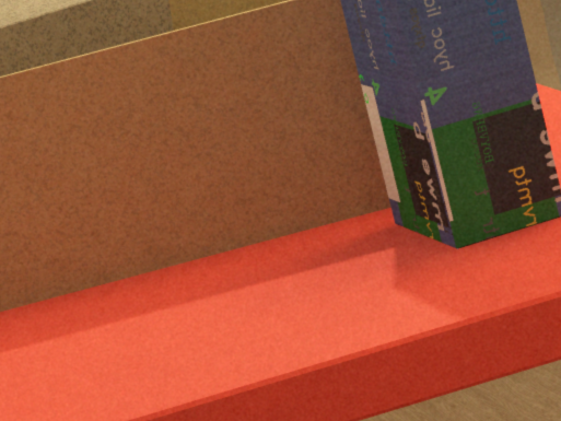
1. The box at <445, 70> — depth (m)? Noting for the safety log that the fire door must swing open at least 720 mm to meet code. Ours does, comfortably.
Around 1.42 m.
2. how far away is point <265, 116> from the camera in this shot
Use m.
Depth: 1.55 m.
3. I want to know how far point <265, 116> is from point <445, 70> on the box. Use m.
It's about 0.16 m.
